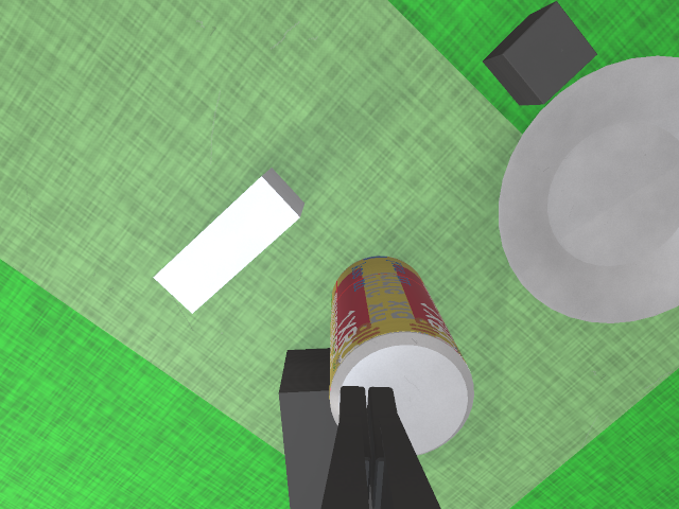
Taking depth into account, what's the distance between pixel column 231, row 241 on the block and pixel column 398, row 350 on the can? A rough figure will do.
0.12m

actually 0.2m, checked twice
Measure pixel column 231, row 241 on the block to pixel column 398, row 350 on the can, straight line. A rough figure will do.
0.2m

